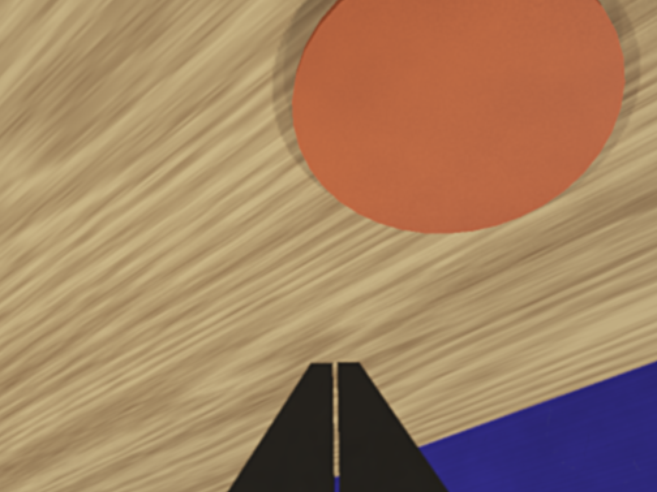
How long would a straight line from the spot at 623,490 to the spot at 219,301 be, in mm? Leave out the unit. 502
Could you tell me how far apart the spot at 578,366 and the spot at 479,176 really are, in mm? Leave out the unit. 130
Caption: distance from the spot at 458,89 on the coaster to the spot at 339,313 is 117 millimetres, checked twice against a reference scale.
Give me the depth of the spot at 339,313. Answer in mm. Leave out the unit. 278
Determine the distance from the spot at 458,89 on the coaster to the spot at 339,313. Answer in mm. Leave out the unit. 117
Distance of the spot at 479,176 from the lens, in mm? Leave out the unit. 218
